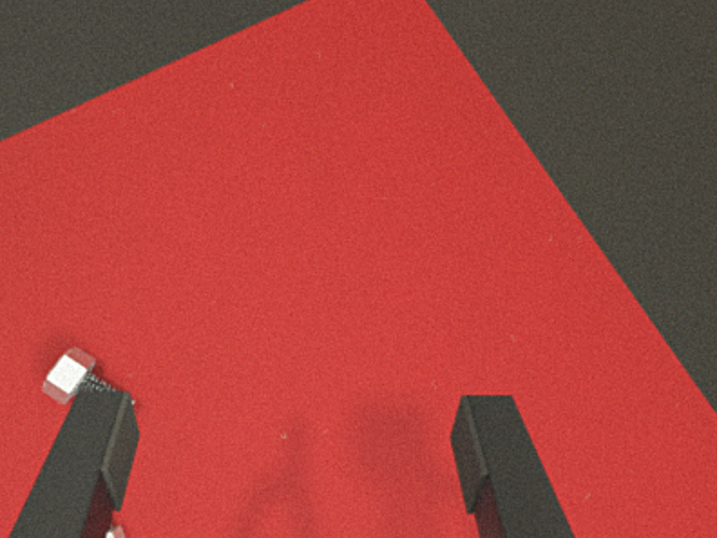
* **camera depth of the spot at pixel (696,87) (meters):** 1.48
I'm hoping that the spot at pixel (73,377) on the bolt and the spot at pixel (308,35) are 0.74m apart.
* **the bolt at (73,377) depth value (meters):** 0.31
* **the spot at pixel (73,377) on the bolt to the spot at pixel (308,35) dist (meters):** 0.28
